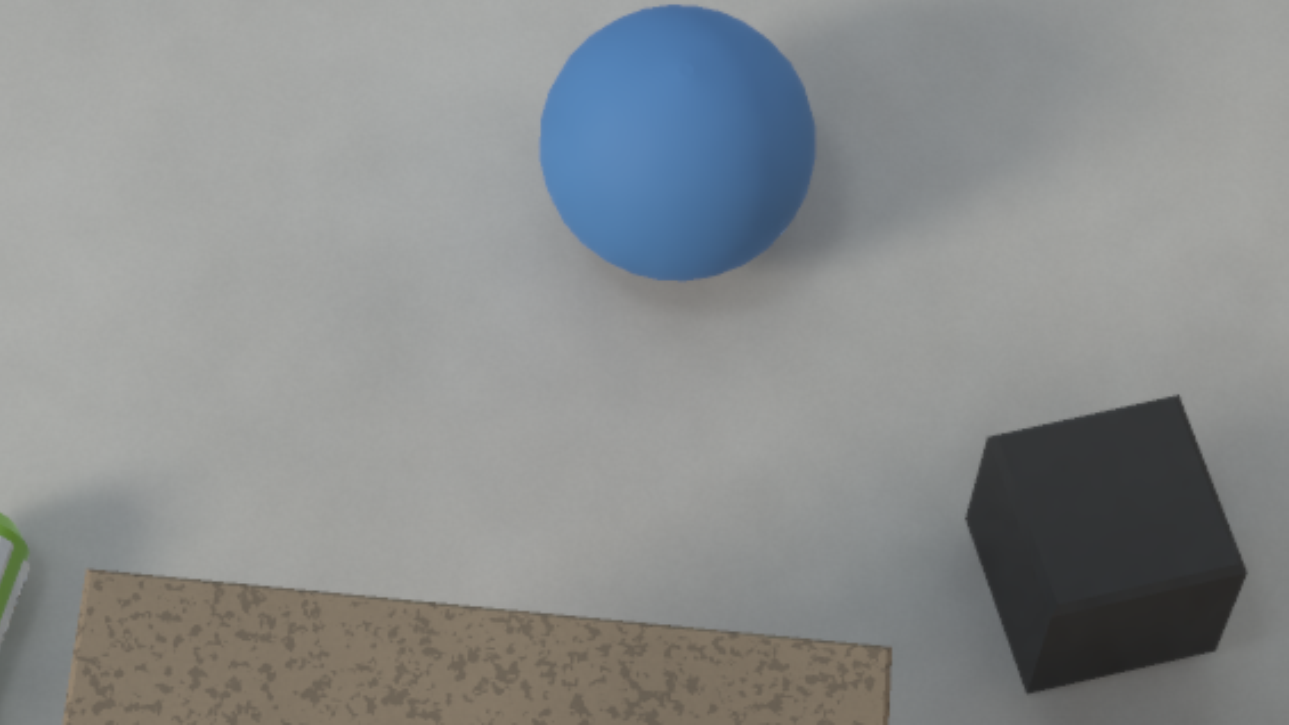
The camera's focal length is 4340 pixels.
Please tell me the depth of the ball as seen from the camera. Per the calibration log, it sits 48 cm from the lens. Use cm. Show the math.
Depth ≈ 48.0 cm (your figure)
There's nothing to calculate: the depth is 48.0 cm.
